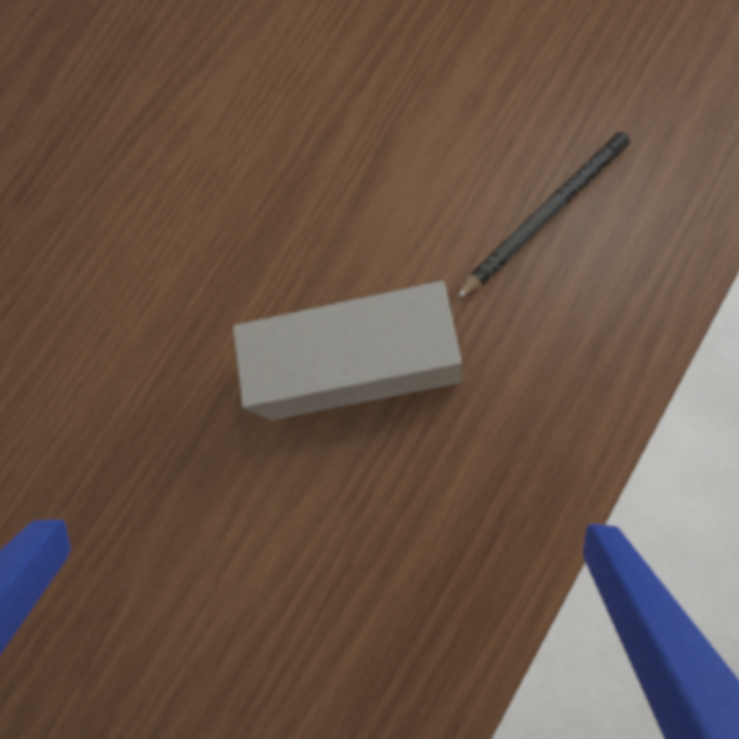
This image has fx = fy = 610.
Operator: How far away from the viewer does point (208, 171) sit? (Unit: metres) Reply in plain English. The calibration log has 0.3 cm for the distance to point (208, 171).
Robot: 0.3 cm can't be right. It looks like about 0.296 m.
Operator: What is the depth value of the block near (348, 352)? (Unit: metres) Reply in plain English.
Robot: It's roughly 0.227 m from the lens.
